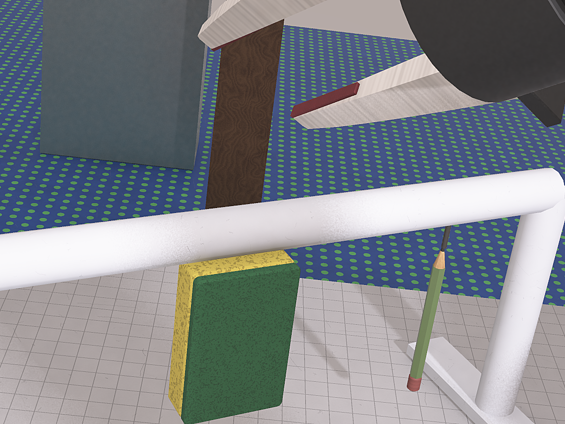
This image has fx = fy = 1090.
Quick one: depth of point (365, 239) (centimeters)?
291.2 centimetres

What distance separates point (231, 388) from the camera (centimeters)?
56.4 centimetres

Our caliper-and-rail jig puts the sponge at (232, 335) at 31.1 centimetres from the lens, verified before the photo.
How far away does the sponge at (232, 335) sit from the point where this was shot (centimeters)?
31.1 centimetres

